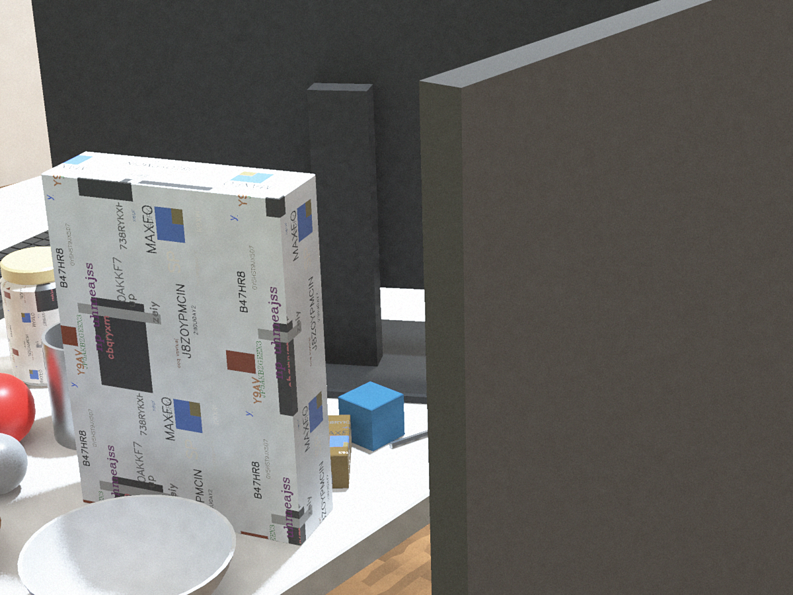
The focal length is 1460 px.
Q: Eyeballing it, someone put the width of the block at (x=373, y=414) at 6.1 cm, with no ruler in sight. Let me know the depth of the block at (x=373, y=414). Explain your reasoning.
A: True size ≈ 5.1 cm
Opposite edges: (351, 426), (403, 401)
Size in the image = √((403 - 351)² + (426 - 401)²) = 58 px
Depth = focal length × true size / size in the image = 1460 × 5.1 / 58 = 128.4 cm
